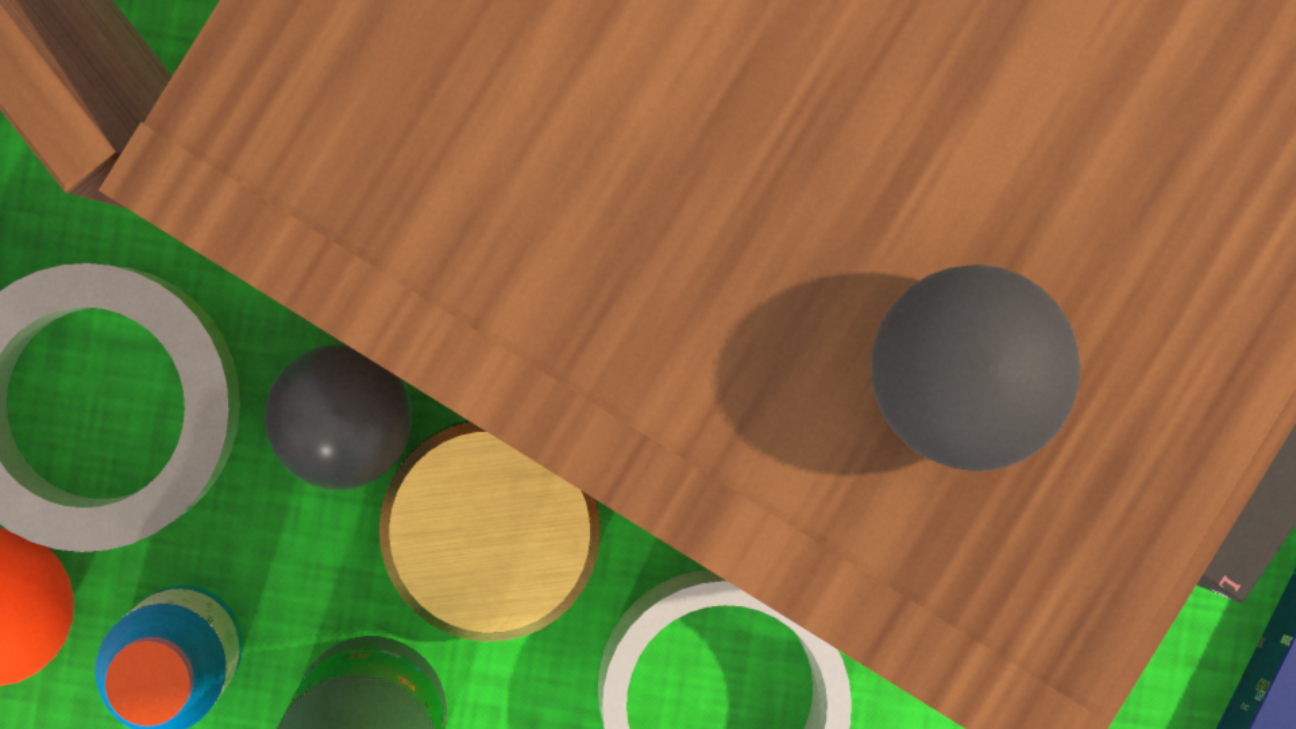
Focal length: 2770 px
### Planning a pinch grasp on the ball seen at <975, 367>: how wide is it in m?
0.042

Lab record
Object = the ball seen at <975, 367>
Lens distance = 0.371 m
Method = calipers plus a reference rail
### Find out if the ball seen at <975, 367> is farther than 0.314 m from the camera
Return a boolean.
True

